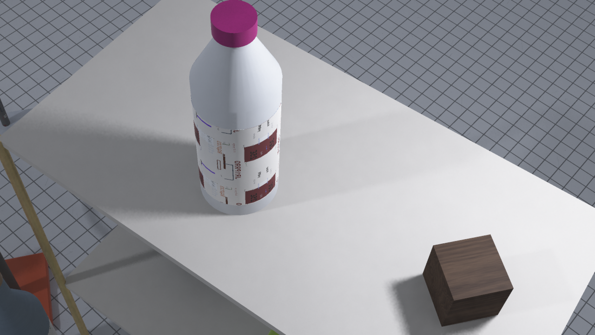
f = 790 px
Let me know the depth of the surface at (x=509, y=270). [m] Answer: 0.618m
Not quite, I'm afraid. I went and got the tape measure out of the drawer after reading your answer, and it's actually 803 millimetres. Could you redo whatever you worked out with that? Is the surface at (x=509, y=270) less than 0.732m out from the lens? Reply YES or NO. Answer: NO
